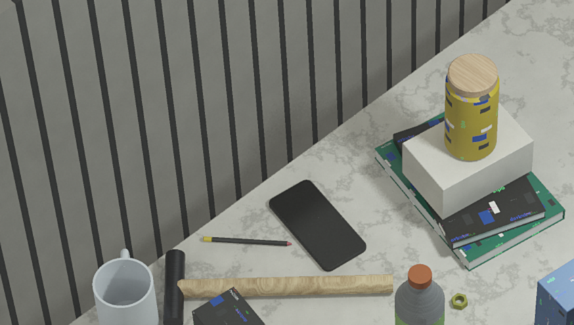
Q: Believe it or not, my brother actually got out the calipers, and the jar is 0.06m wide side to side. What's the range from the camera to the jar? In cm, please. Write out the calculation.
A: True size ~ 6.0 cm (from the question)
Opposite edges: (444, 106), (497, 107)
Size in pixels = sqrt((497 - 444)**2 + (107 - 106)**2) = 53 px
Focal length ~ 2440 px
Distance = focal length * true size / size in pixels = 2440 * 6.0 / 53 = 276.2 cm
